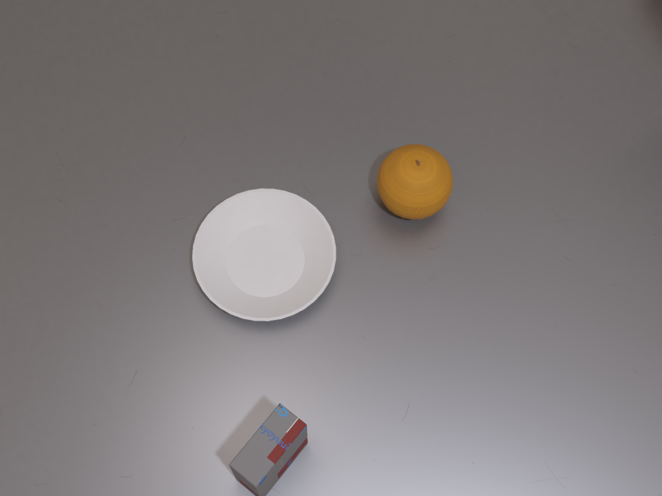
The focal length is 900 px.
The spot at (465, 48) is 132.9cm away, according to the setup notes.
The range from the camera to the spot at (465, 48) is 132.9cm.
